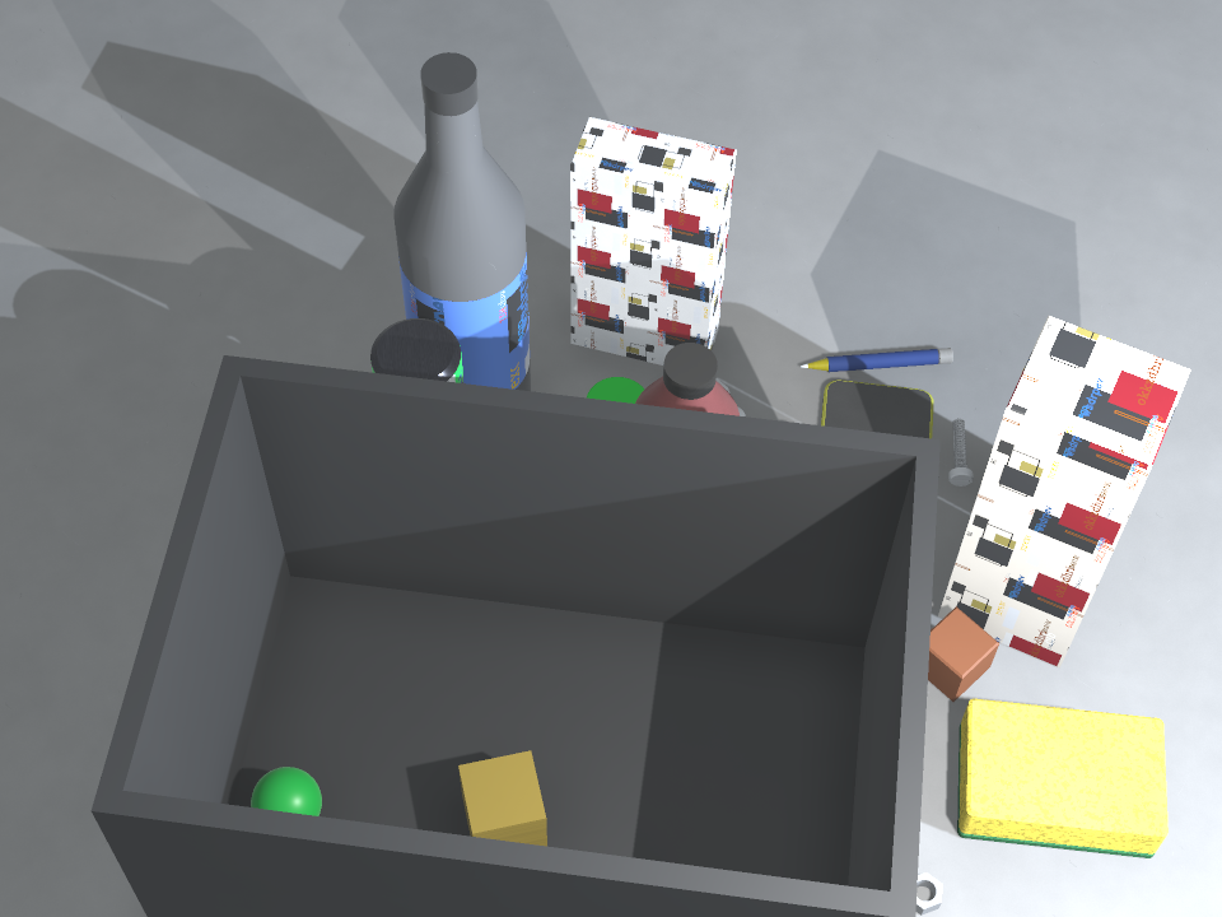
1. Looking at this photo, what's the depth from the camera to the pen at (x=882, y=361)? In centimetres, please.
131.9 centimeters
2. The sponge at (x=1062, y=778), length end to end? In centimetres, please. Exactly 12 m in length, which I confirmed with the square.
About 11.7 centimeters, going by the photo. Is 12 m a typo?
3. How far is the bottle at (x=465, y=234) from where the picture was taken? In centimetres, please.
112.5 centimeters
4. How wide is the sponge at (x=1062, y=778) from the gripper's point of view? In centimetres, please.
7.9 centimeters
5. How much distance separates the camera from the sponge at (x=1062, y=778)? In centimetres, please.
113.2 centimeters
